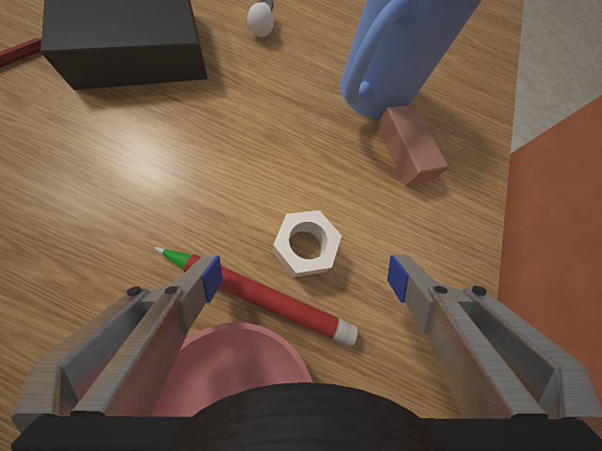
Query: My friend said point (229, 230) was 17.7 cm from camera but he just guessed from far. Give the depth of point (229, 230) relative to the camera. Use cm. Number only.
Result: 16.4
